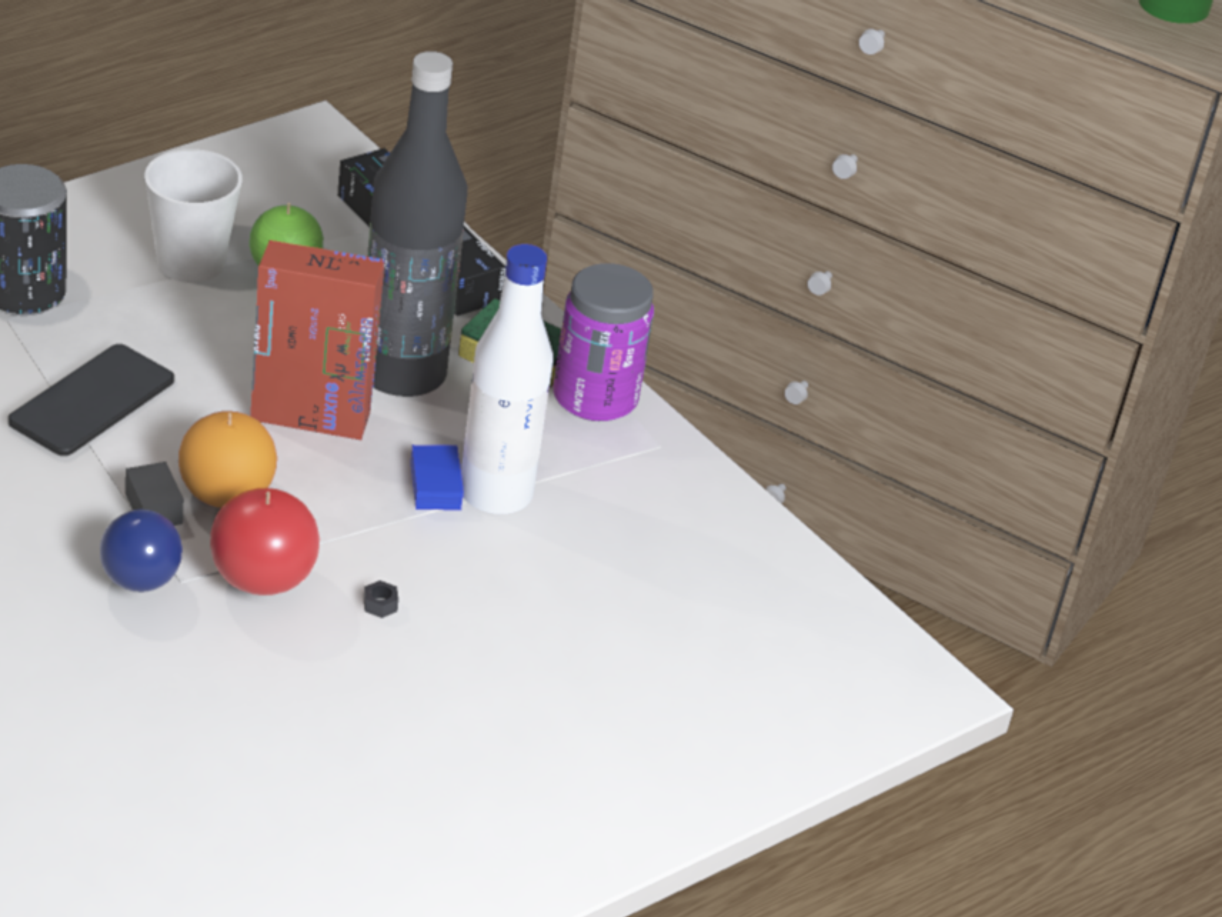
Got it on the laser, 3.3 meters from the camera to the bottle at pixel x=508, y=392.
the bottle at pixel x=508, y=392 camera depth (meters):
3.3
